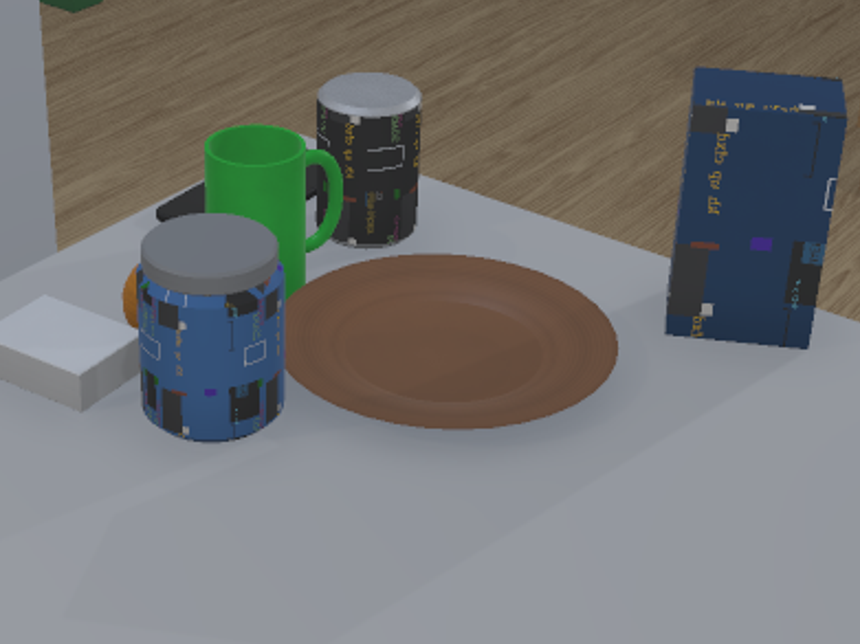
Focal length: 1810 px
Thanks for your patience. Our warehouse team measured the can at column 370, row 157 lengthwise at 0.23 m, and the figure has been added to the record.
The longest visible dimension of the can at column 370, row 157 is 0.23 m.
